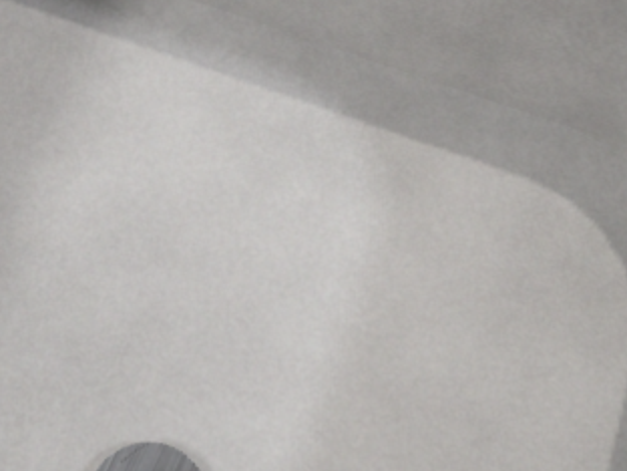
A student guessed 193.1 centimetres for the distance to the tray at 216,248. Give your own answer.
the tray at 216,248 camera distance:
16 centimetres
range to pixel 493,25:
15.5 centimetres
